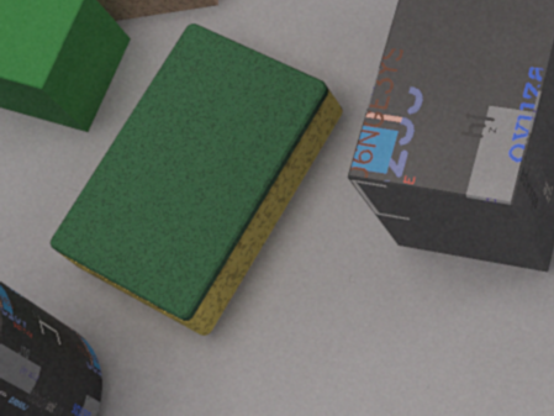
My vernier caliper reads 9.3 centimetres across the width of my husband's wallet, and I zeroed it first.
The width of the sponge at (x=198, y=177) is 7.9 centimetres.
